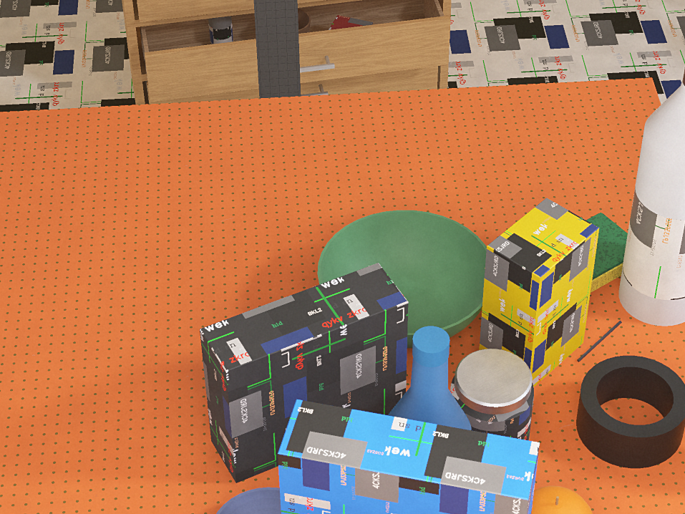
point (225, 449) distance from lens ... 1.58 m.
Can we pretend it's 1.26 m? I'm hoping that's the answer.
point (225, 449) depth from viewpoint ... 1.58 m.
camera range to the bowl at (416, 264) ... 1.78 m.
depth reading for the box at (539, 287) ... 1.56 m.
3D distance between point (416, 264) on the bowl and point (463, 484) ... 0.58 m.
